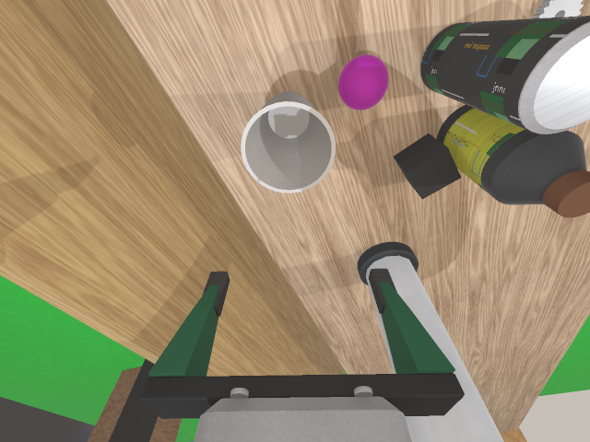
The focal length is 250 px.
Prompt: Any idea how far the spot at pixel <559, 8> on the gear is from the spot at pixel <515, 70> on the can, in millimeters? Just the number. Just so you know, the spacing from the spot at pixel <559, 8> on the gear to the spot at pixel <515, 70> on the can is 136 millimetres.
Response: 136

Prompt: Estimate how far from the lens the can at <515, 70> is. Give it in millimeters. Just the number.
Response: 117

